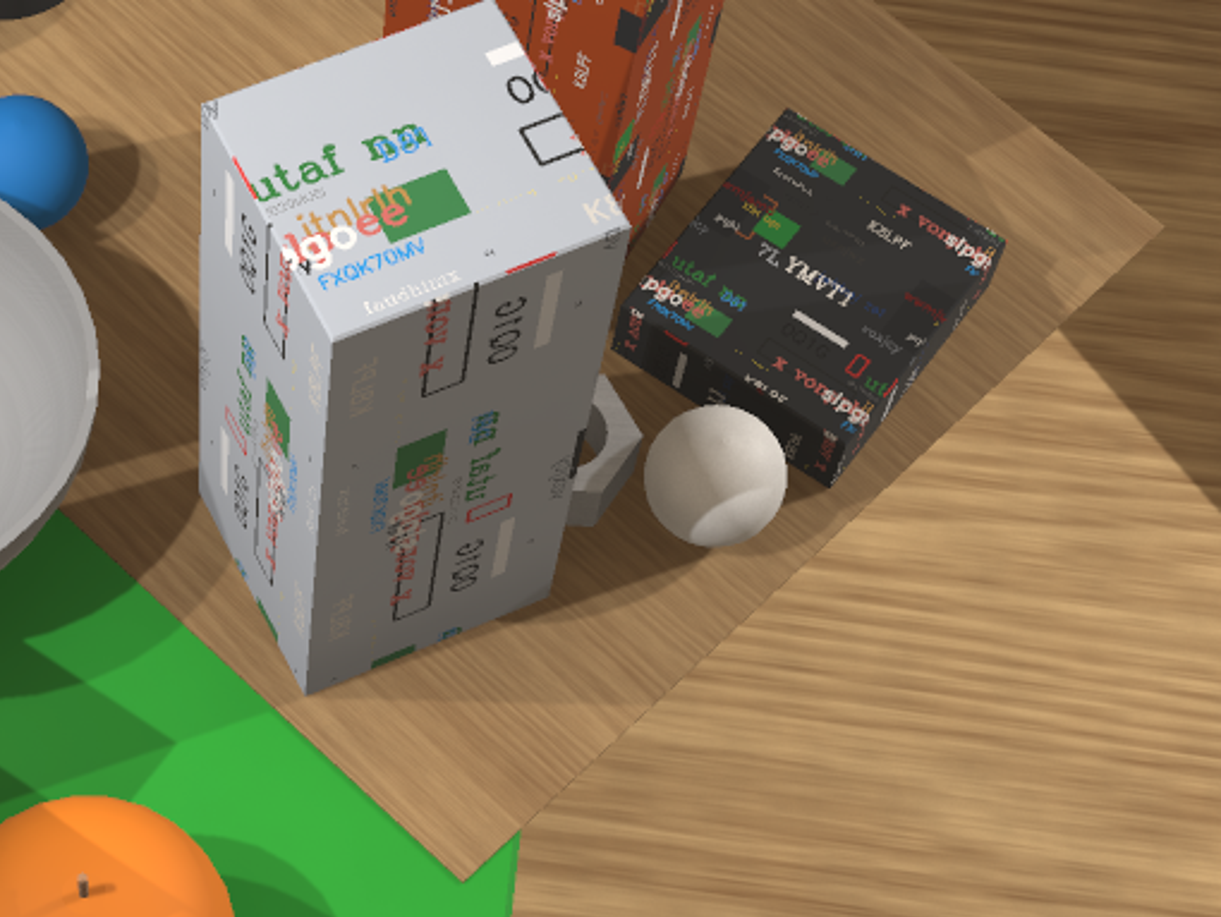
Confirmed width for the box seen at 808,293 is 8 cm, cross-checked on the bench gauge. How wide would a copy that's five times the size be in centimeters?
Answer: 40 cm
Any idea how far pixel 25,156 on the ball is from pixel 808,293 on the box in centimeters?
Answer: about 23 cm
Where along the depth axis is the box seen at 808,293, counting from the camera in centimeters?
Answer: about 91 cm
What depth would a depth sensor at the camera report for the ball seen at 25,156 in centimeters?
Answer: about 91 cm
